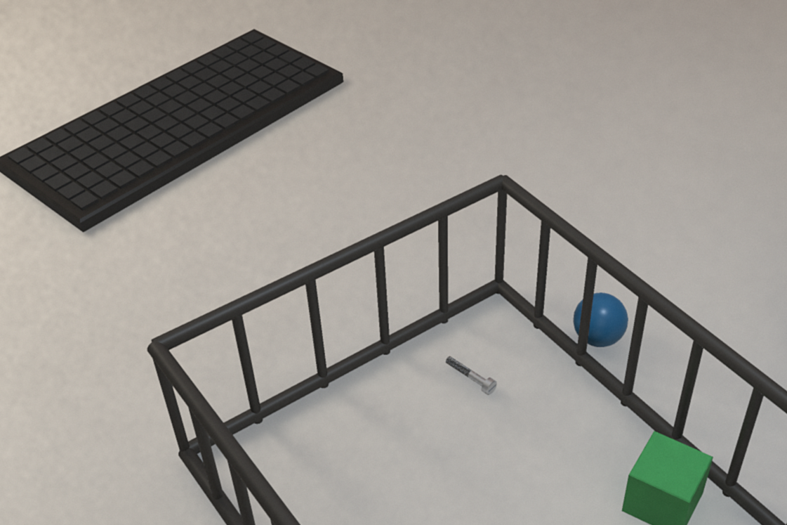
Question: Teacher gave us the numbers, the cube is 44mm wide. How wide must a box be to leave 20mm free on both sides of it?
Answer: 84mm

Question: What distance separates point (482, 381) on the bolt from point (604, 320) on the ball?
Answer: 98mm

